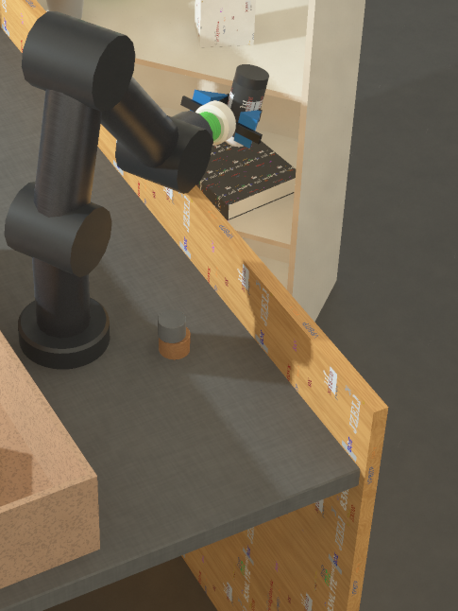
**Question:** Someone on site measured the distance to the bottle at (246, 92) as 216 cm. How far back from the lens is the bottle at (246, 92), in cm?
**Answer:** 216

